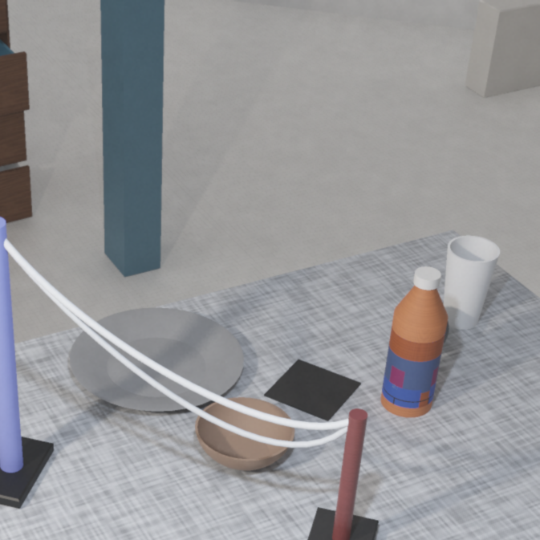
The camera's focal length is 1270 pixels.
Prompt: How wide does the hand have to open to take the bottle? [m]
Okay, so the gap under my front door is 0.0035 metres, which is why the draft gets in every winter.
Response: 0.06 metres

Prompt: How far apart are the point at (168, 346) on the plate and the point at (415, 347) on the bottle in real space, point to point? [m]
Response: 0.34 metres

